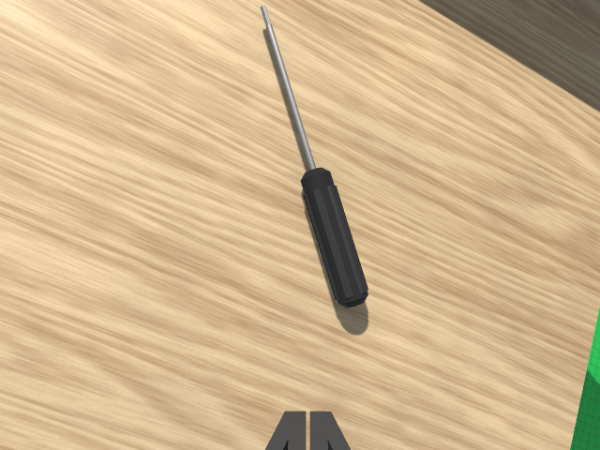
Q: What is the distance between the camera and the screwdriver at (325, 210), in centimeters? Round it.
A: 24 centimeters
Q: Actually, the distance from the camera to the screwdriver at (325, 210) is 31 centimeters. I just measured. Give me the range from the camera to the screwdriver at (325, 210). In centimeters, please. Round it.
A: 31 centimeters
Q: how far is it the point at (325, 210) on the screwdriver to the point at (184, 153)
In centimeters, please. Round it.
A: 9 centimeters
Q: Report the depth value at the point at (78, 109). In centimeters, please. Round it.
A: 29 centimeters
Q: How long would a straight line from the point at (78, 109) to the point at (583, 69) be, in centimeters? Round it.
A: 38 centimeters
